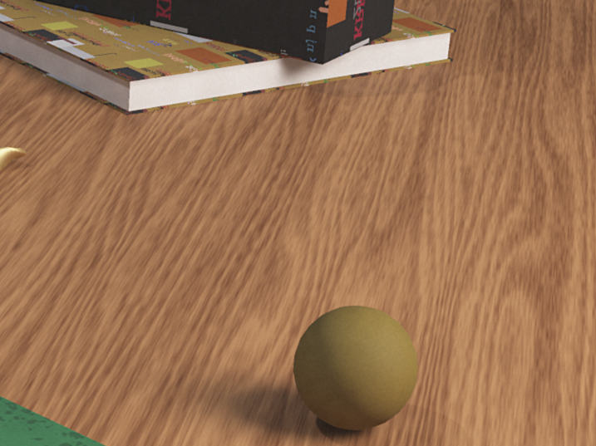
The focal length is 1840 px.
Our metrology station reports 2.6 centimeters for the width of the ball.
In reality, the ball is 2.6 centimeters wide.
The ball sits 38 centimeters from the camera.
